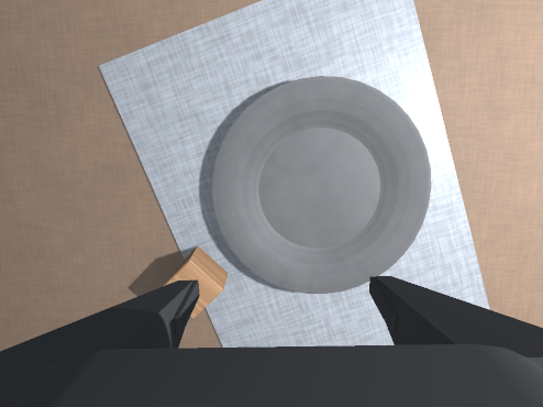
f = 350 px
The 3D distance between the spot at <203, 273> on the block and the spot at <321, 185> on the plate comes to 16.3 centimetres.
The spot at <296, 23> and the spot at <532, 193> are 33.4 centimetres apart.
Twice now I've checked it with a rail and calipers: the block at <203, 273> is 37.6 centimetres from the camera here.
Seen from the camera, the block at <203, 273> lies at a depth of 37.6 centimetres.
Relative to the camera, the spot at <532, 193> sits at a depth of 41.9 centimetres.
